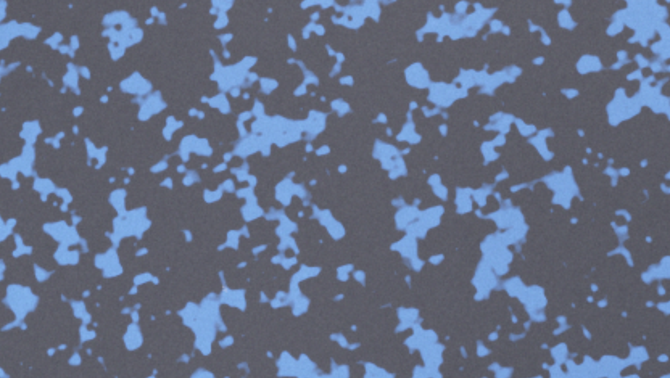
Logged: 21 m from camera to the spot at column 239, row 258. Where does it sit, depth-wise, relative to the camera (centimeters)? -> Roughly 21 centimeters. The 21 m figure must have the wrong number or unit.
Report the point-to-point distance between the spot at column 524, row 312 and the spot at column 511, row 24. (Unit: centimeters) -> About 5 centimeters
